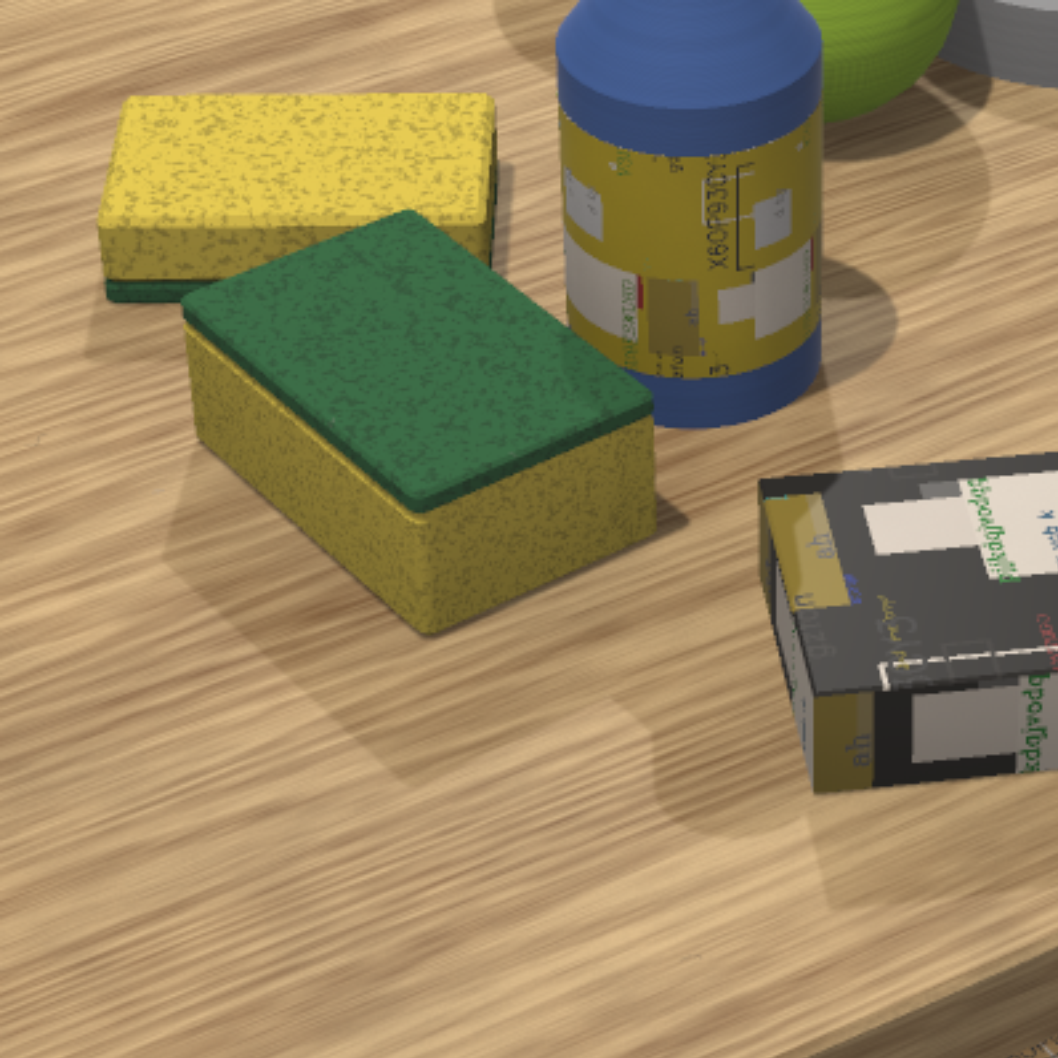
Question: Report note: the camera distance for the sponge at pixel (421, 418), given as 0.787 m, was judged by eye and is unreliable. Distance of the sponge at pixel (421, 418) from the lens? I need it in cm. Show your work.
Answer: Physical size ≈ 7.5 cm
Edge pixels: (312, 535), (523, 295)
Apparent size = √((523 - 312)² + (535 - 295)²) = 320 px
Focal length ≈ 4120 px
Distance = focal length · physical size / apparent size = 4120 · 7.5 / 320 = 96.6 cm
